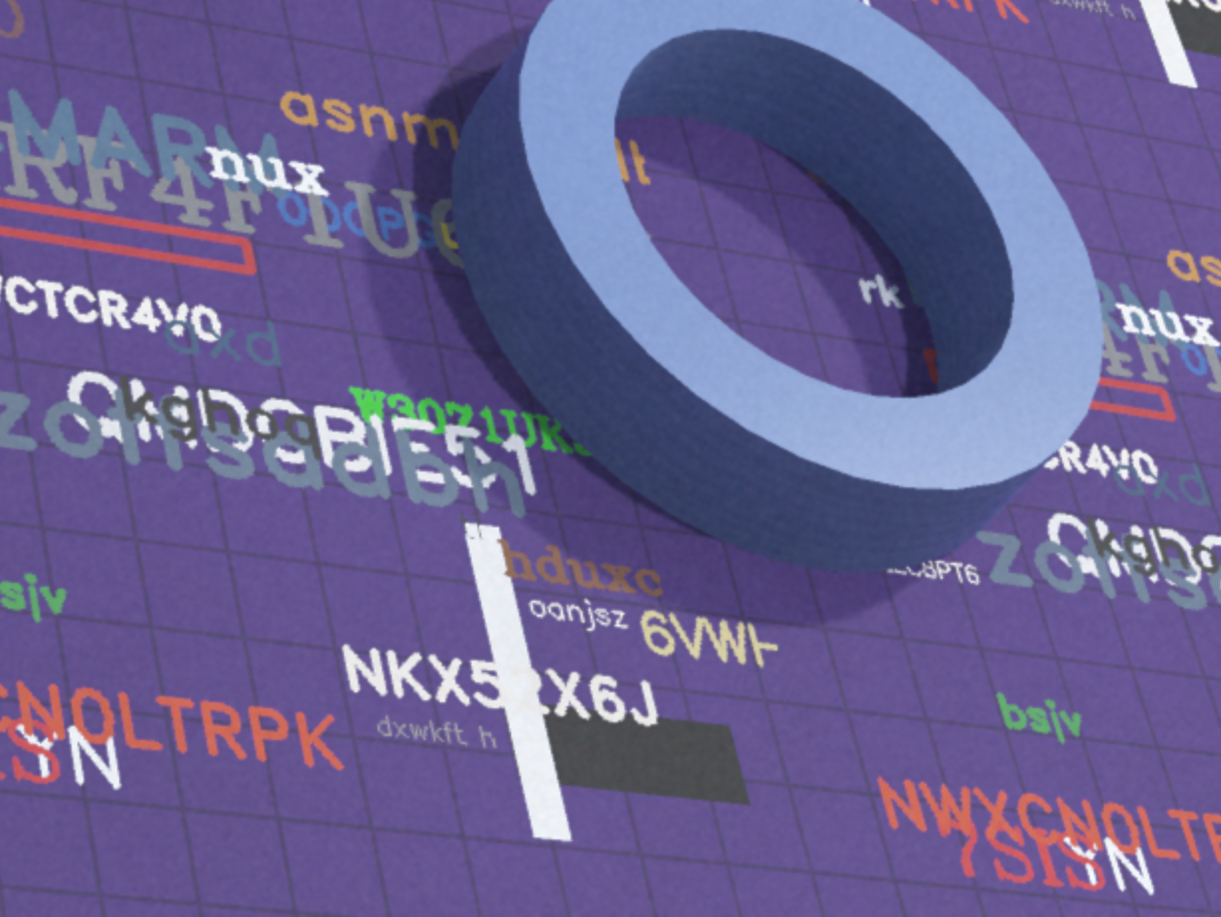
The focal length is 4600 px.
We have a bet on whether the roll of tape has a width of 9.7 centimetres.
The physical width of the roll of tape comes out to 10.8 centimetres.
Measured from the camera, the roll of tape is 71.9 centimetres away.
